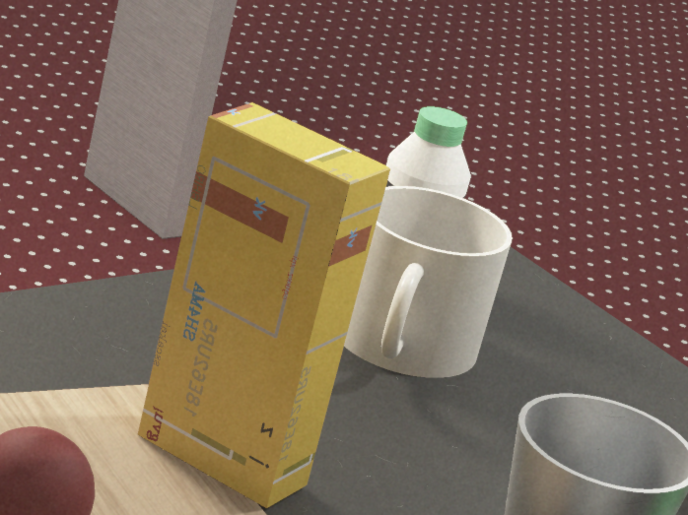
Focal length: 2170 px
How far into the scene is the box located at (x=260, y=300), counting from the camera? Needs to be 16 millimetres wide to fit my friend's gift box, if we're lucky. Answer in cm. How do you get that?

Physical size ≈ 9.1 cm
Edge pixels: (171, 282), (348, 328)
Size in pixels = √((348 - 171)² + (328 - 282)²) = 183 px
Distance from the camera = focal length × physical size / size in pixels = 2170 × 9.1 / 183 = 107.9 cm
